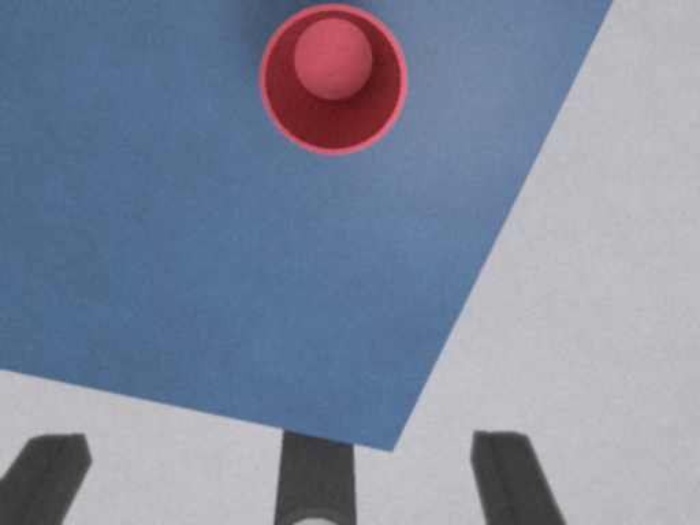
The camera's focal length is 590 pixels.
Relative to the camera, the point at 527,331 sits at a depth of 134.5 centimeters.
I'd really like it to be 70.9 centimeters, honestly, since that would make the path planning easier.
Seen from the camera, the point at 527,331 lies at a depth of 134.5 centimeters.
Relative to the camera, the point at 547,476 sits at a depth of 158 centimeters.
